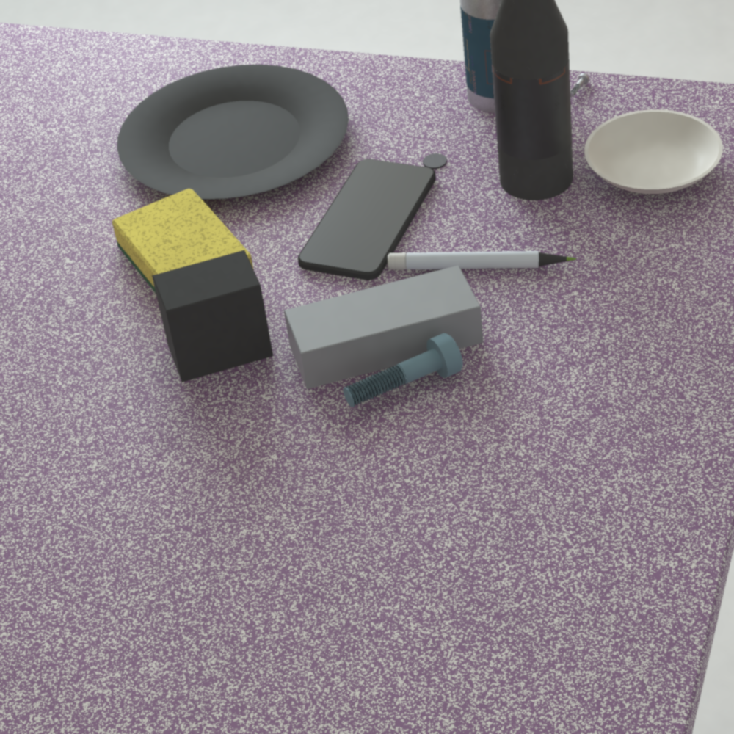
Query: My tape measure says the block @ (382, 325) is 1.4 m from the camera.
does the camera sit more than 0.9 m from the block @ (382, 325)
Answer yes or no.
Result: Yes.
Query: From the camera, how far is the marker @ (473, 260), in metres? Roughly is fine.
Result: ~1.5 m.
